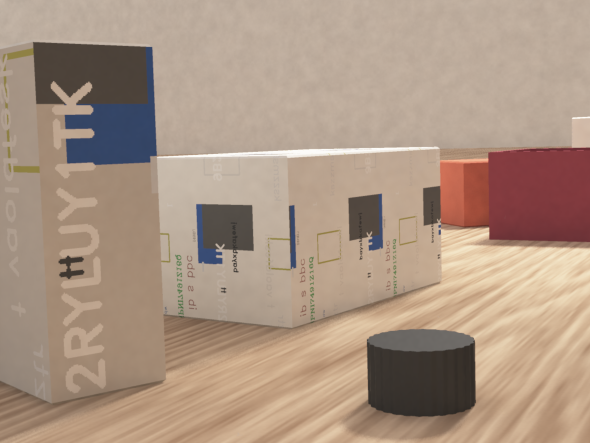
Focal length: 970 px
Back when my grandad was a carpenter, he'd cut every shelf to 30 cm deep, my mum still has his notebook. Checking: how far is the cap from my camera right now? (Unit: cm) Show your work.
Actual span ≈ 2.7 cm
Endpoints: (367, 373), (474, 372)
Span in pixels = √((474 − 367)² + (373 − 372)²) = 107 px
Distance = focal length × actual span / span in pixels = 970 × 2.7 / 107 = 24.5 cm
